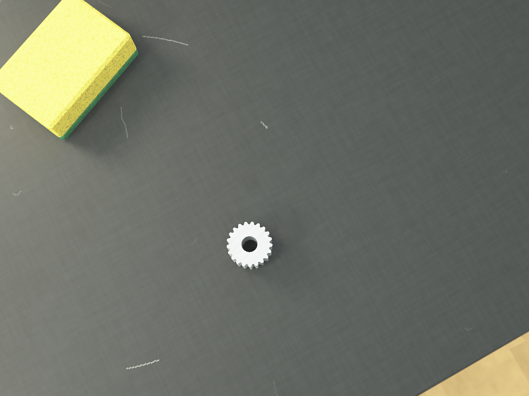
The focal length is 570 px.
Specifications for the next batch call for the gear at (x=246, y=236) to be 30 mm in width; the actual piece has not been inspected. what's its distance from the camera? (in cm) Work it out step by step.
Real span: about 3.0 cm
Edges: (227, 245), (271, 245)
Apparent span = 271 - 227 = 44 px
Distance = focal length * real span / apparent span = 570 * 3.0 / 44 = 38.9 cm
